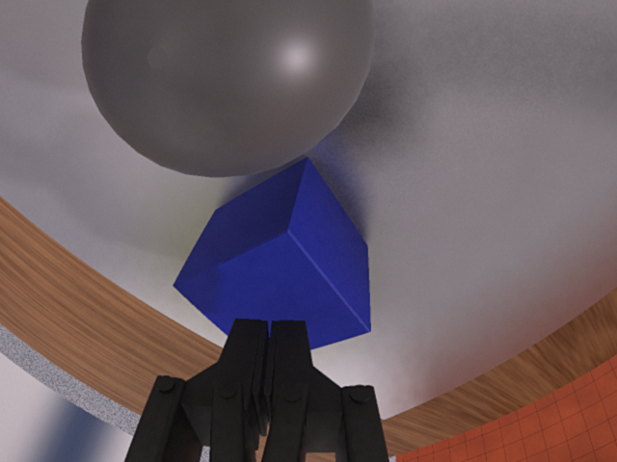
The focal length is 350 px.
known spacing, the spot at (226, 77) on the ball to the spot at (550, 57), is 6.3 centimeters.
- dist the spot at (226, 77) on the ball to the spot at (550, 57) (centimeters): 6.3
